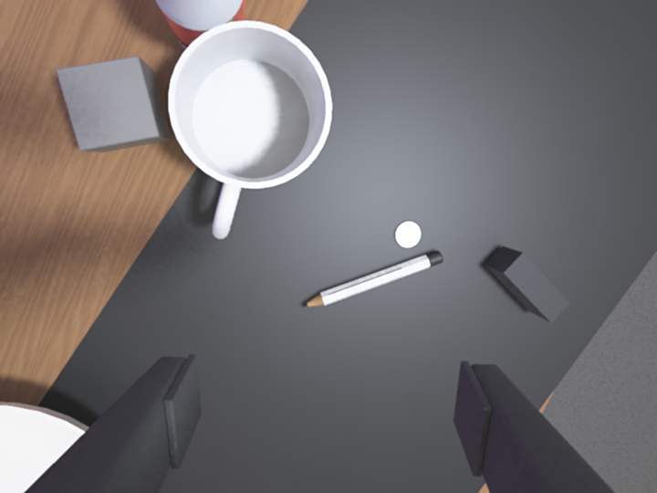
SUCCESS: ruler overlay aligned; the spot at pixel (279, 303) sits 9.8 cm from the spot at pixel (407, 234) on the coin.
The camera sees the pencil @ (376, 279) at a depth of 30.8 cm.
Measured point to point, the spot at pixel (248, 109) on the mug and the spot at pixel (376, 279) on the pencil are 13.6 cm apart.
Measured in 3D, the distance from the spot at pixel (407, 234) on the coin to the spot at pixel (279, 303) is 9.8 cm.
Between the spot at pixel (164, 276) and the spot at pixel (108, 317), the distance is 4.4 cm.
